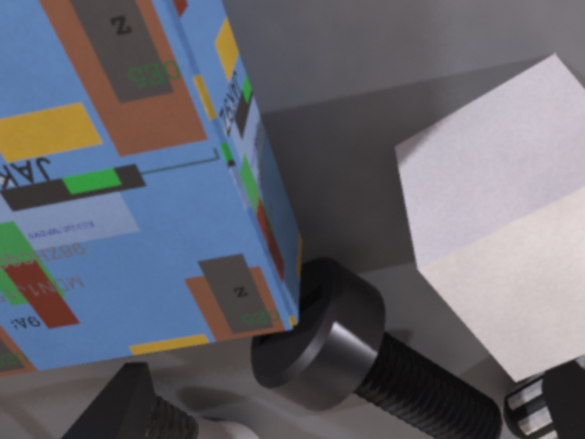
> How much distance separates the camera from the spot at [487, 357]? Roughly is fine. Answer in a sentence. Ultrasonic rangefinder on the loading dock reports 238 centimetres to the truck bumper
The camera is separated from the spot at [487, 357] by 16 centimetres.
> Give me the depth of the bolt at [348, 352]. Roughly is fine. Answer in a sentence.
The distance between the lens and the bolt at [348, 352] is 11 centimetres.
